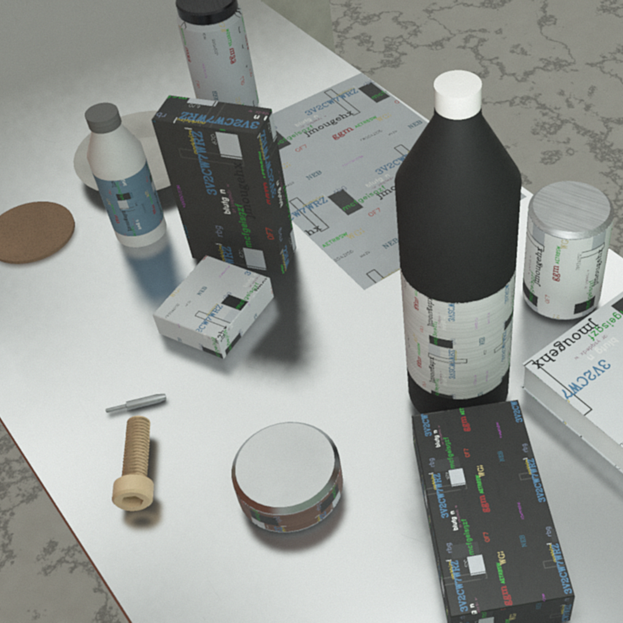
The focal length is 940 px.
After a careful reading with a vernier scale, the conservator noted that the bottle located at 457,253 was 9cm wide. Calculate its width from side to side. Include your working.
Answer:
True span = 9.0 cm (given)
There's nothing to calculate: the width is 9.0 cm.
